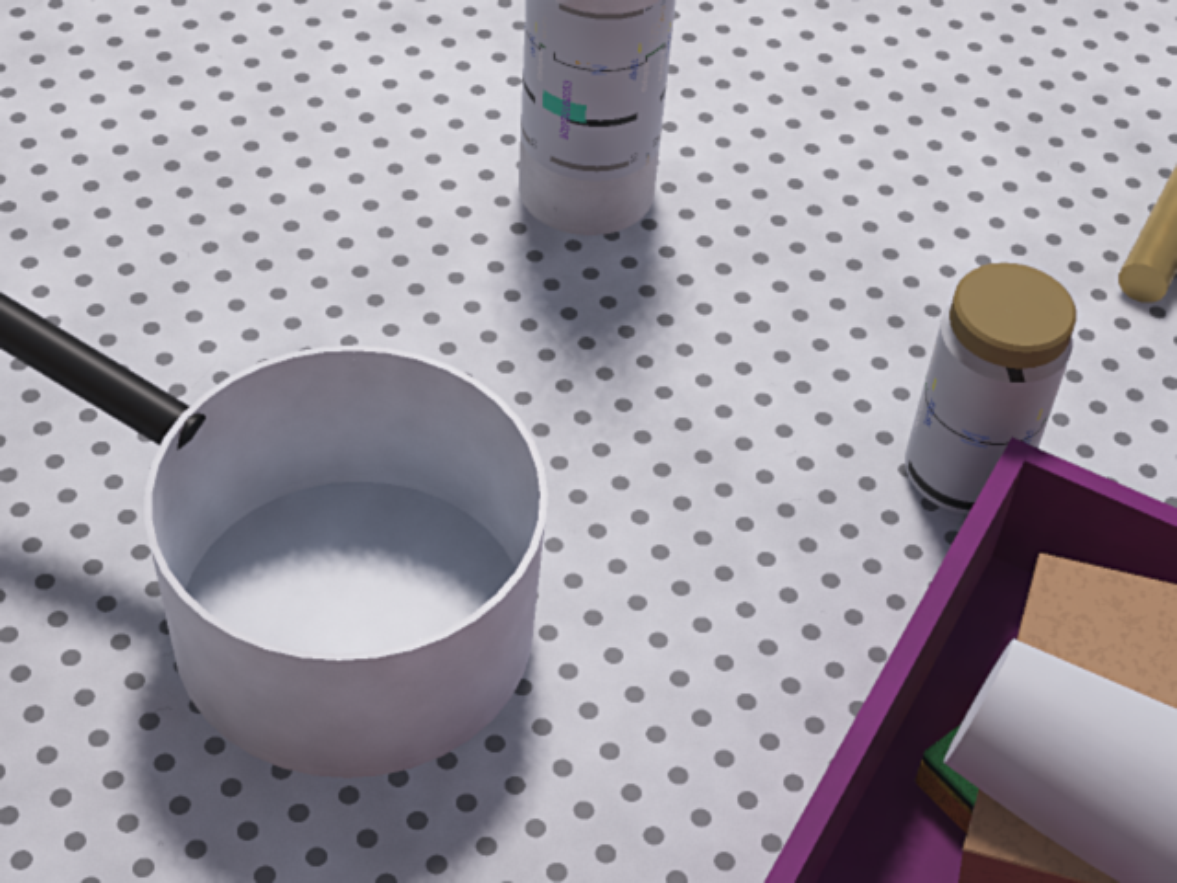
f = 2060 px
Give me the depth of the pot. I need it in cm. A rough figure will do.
Somewhere near 97 centimetres.
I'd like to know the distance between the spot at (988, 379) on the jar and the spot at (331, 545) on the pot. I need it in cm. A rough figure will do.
Approximately 31 centimetres.
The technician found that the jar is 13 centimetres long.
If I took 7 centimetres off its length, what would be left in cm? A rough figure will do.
It works out to 6 centimetres.
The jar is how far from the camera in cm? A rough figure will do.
The depth is 94 centimetres.
